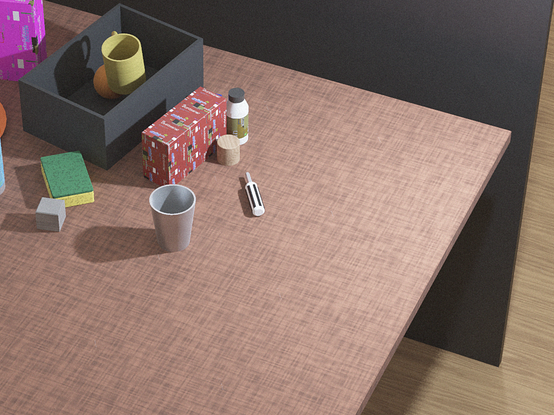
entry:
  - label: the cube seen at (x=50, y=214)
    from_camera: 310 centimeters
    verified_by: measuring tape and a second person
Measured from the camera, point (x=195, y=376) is 287 centimeters away.
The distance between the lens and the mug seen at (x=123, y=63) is 326 centimeters.
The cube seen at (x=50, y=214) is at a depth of 310 centimeters.
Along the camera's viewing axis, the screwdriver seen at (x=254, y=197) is 317 centimeters out.
